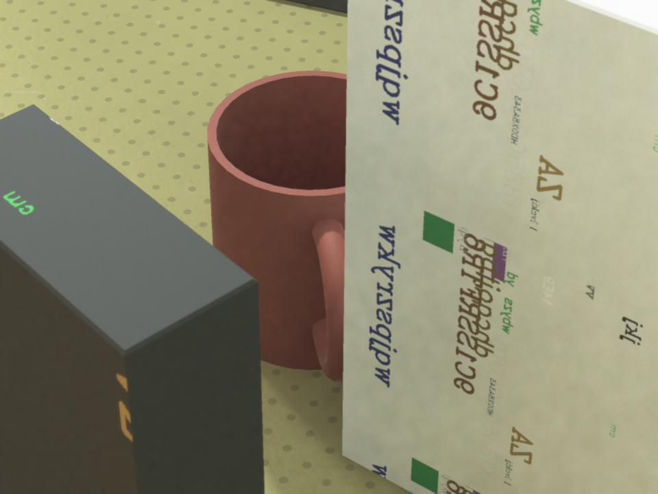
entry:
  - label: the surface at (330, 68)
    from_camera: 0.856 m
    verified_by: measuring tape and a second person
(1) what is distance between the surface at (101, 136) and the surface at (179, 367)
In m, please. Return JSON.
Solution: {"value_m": 0.395}
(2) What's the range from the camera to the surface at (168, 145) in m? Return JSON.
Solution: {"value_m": 0.809}
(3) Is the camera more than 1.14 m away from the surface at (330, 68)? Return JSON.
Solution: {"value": false}
